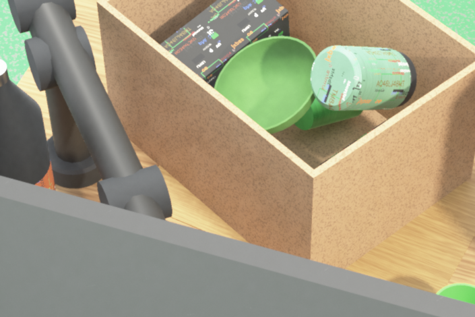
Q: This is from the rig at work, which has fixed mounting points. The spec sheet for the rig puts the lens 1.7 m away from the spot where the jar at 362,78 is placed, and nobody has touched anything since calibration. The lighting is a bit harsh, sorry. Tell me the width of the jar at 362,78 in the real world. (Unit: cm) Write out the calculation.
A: Distance ≈ 170.0 cm (from the question)
Opposite edges: (363, 46), (363, 109)
Apparent size = 109 − 46 = 63 px
Focal length ≈ 1390 px
Actual size = distance × apparent size ÷ focal length = 170.0 × 63 ÷ 1390 = 7.7 cm
